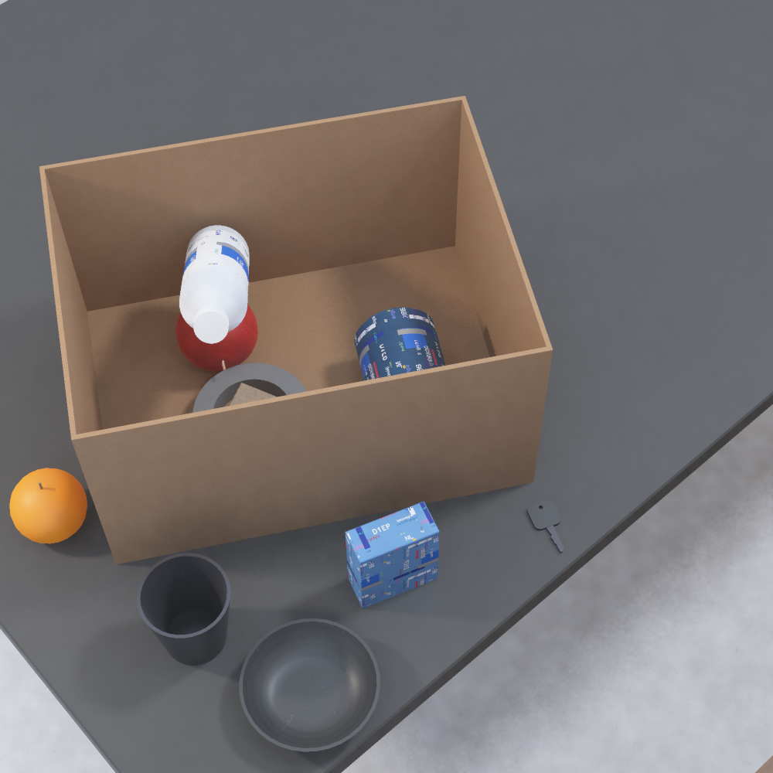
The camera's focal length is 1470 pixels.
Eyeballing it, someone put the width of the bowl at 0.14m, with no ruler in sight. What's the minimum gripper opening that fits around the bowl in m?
0.12
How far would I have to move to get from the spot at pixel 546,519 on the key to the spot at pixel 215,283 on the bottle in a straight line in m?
0.38
